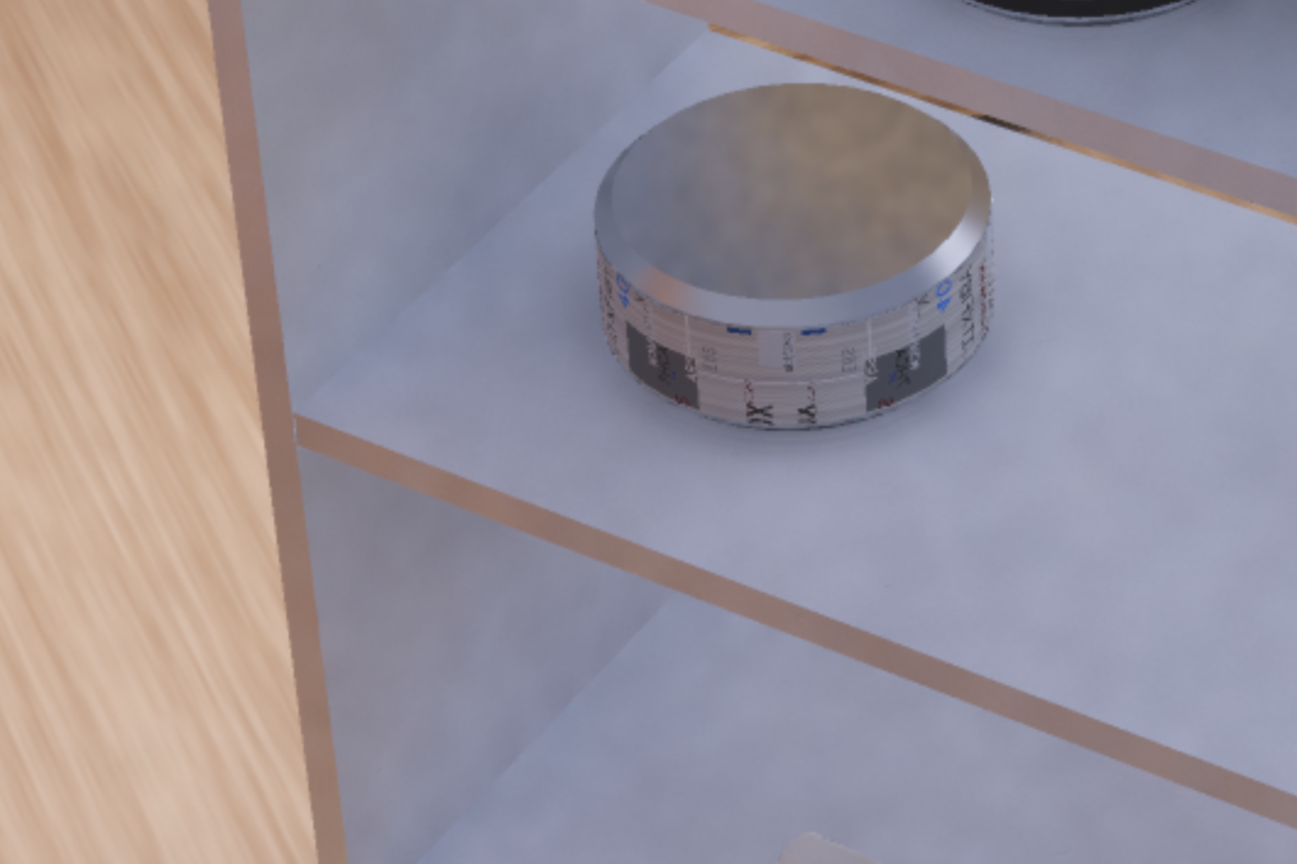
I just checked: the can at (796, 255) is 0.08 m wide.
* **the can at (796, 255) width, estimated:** 0.08 m.
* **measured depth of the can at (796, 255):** 1.16 m.
